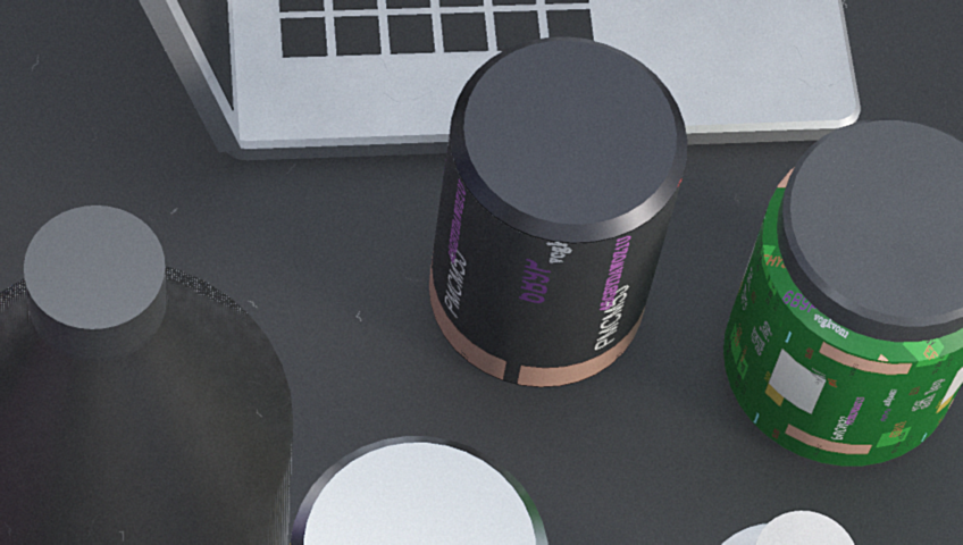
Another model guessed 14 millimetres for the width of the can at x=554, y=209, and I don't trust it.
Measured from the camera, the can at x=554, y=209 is 840 millimetres away.
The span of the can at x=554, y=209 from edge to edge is 72 millimetres.
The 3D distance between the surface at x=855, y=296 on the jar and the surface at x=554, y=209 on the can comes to 95 millimetres.
